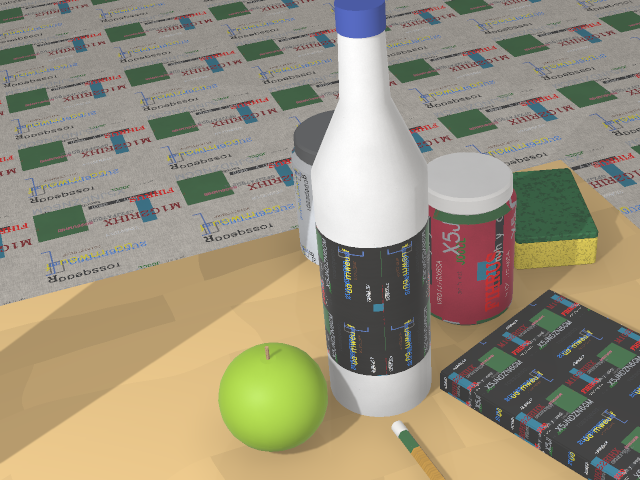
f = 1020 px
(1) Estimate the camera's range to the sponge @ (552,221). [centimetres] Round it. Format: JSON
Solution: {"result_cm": 87}
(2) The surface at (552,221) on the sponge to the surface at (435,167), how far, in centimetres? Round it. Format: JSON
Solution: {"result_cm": 14}
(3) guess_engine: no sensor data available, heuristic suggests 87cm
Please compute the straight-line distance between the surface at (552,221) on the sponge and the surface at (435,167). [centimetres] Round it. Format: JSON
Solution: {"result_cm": 14}
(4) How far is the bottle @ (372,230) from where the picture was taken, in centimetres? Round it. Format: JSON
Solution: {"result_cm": 65}
